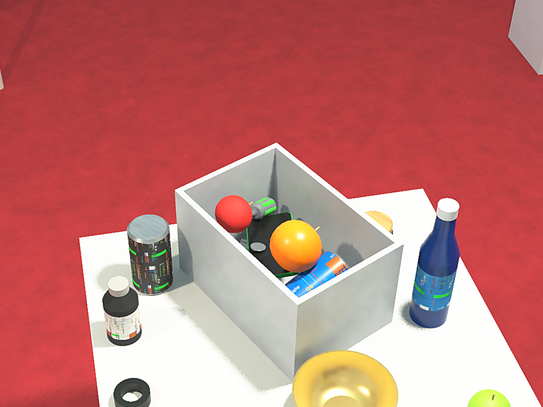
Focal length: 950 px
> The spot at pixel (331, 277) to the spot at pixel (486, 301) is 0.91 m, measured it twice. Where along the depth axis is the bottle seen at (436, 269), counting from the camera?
1.2 m
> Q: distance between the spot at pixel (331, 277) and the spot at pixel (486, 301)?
0.91 m
